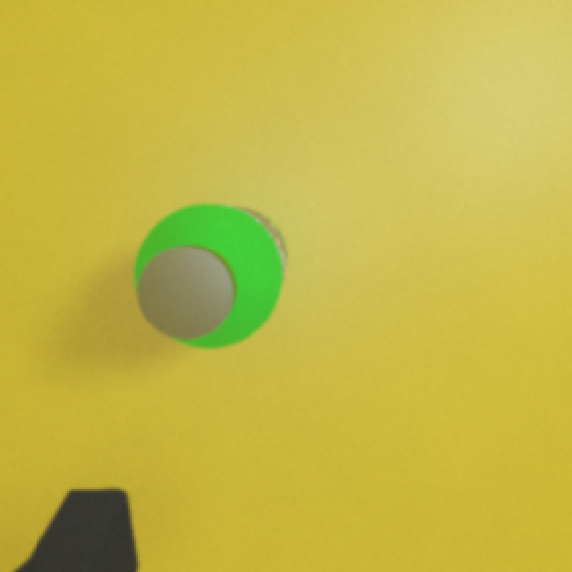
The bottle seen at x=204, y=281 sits 21 centimetres from the camera.
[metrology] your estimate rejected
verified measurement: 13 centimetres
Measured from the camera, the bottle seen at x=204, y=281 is 13 centimetres away.
